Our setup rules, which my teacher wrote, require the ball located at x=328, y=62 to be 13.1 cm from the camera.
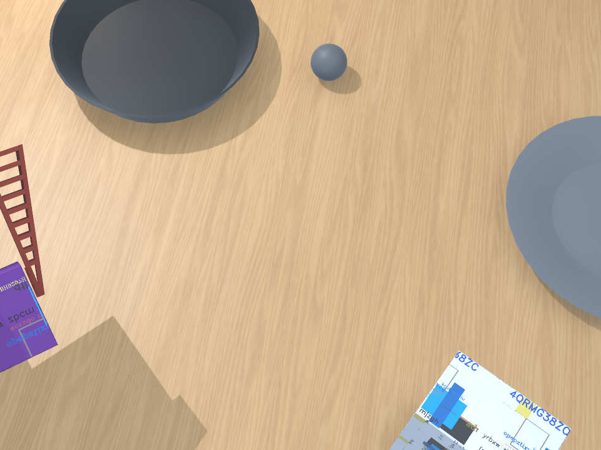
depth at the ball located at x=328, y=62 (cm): 85.7
